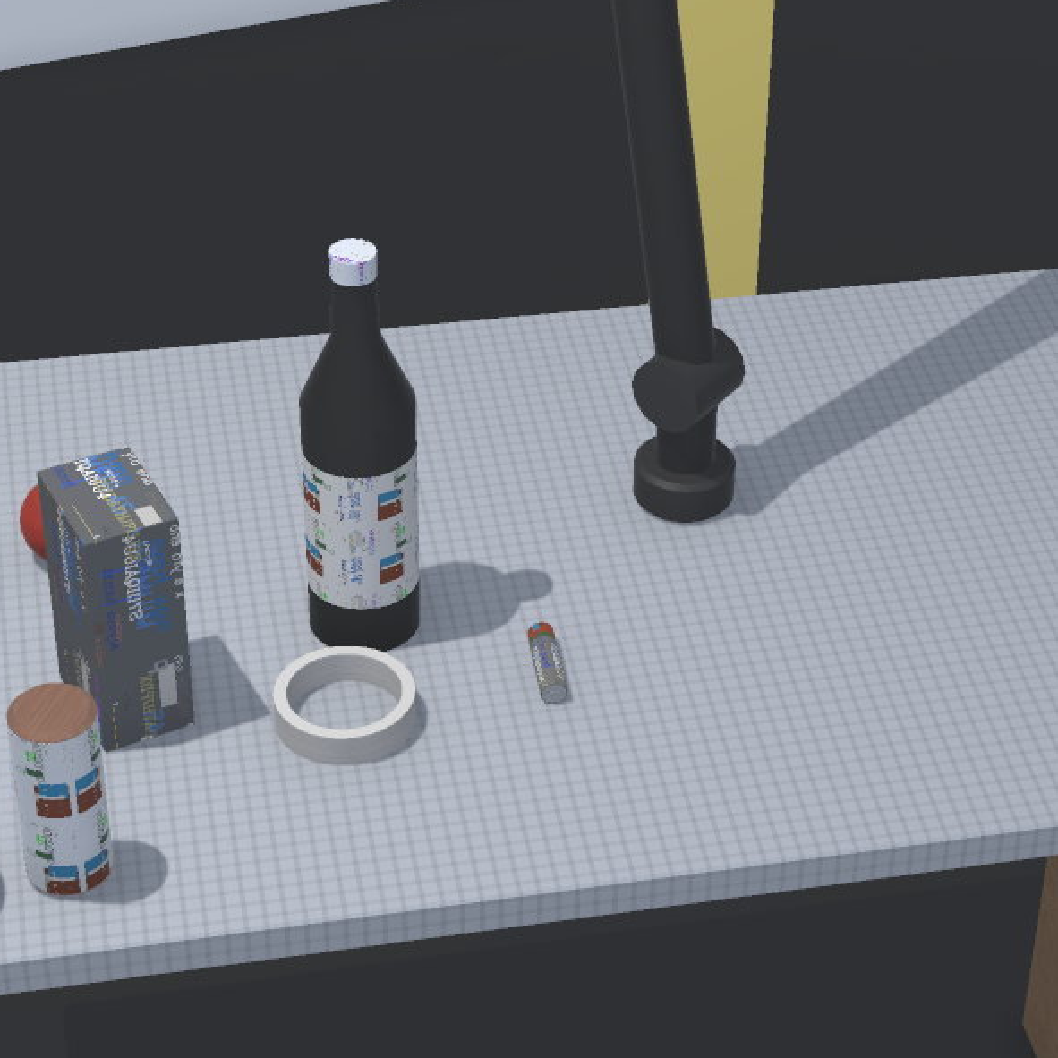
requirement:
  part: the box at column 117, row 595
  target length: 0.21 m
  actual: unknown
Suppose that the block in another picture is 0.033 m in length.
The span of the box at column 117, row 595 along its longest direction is 0.19 m.
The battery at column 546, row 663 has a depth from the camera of 2.02 m.
